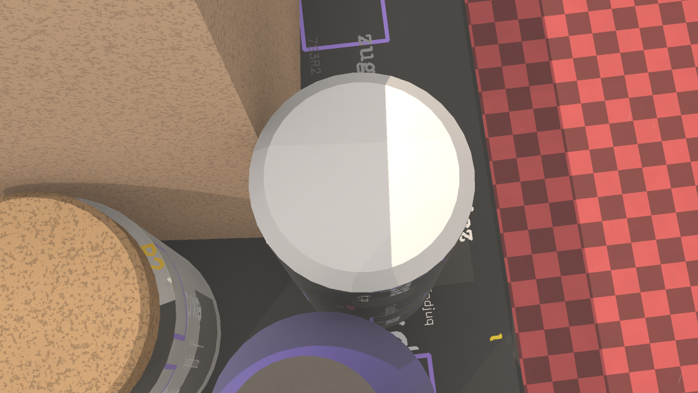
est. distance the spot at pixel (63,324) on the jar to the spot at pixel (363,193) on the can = 9.1 cm
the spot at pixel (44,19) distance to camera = 13.8 cm
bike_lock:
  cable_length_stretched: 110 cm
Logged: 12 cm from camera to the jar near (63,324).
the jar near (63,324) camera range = 12 cm
